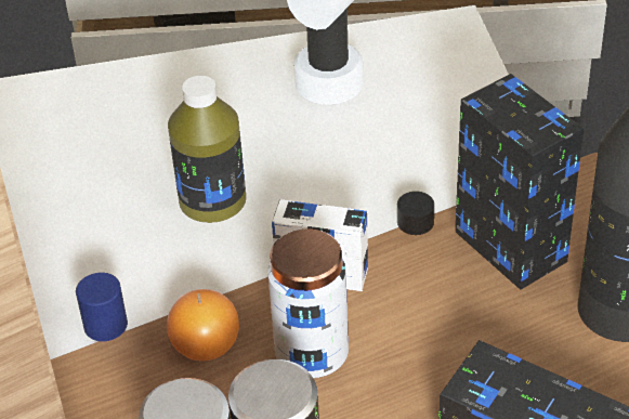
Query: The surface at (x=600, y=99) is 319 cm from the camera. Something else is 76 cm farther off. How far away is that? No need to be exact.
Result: 395 cm.
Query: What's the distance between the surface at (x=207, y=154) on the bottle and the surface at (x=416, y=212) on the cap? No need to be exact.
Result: 26 cm.
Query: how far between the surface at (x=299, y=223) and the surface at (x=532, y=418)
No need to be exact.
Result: 36 cm.
